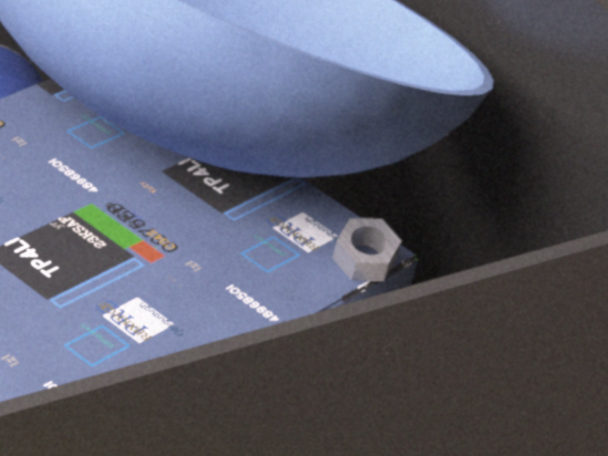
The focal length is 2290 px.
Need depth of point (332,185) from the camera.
861 mm
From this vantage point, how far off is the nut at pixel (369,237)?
653 mm
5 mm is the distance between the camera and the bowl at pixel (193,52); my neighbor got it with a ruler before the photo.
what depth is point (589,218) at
675 mm
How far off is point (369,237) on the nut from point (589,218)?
69 mm
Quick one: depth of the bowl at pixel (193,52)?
That 5 mm doesn't fit this picture. I'd estimate 590 mm.
